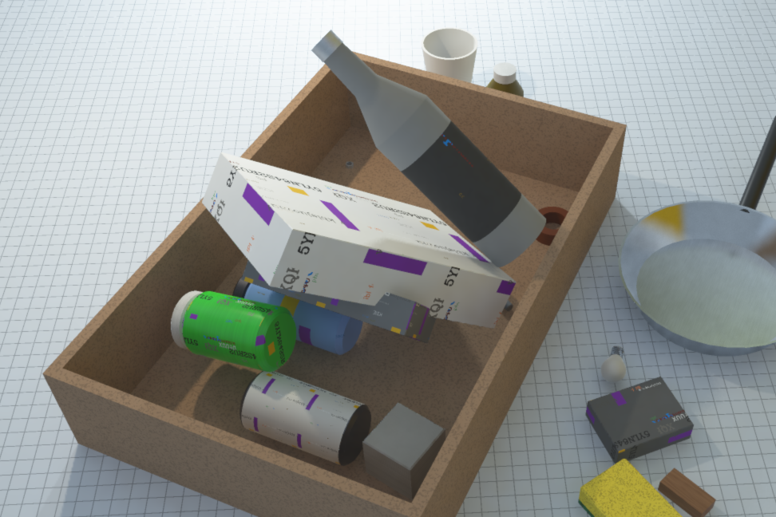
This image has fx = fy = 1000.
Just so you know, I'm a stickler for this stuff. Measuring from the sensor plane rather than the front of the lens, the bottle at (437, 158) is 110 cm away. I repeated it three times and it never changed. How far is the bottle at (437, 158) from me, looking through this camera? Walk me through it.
Distance ≈ 110.0 cm, as given
There's nothing to calculate: the depth is 110.0 cm.
